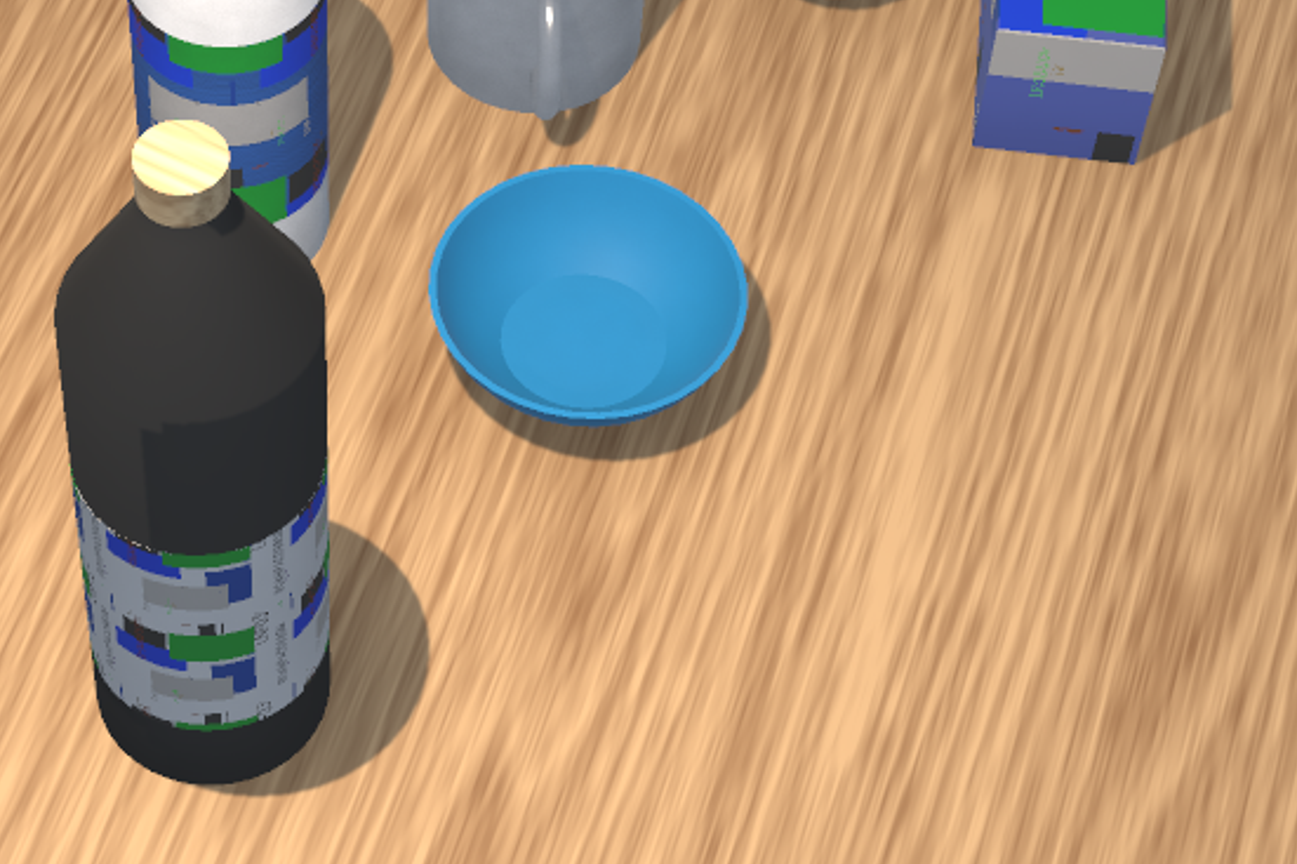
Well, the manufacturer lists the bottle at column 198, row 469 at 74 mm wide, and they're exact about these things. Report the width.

74 mm

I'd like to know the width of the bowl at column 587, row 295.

109 mm

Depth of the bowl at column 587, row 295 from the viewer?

1277 mm

